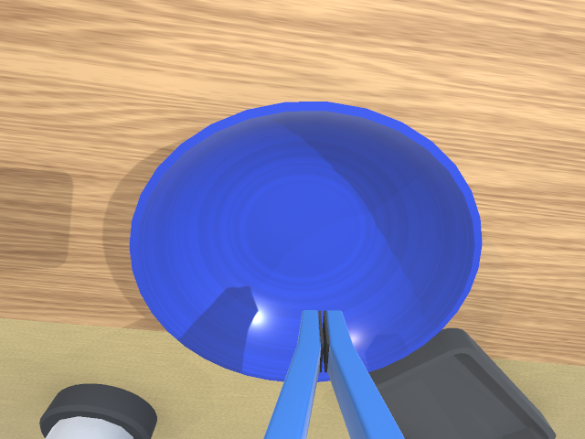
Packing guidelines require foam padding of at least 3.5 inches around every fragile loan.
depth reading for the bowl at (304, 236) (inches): 7
